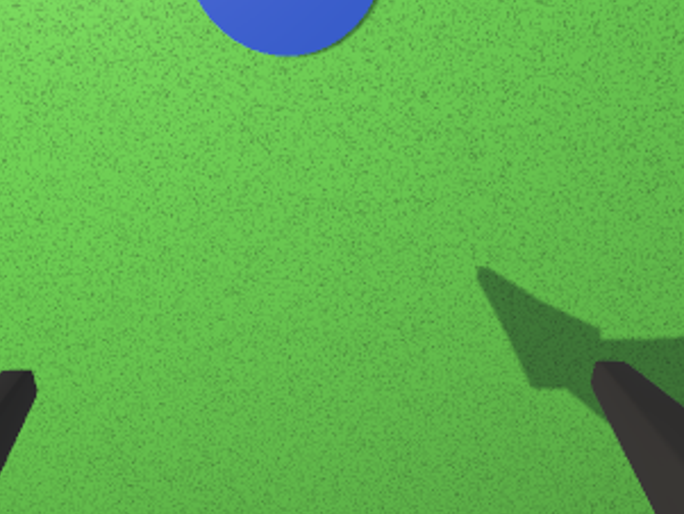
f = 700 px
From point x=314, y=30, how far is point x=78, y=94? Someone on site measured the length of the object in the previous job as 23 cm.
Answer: 12.8 cm.
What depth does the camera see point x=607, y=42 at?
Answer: 36.6 cm.
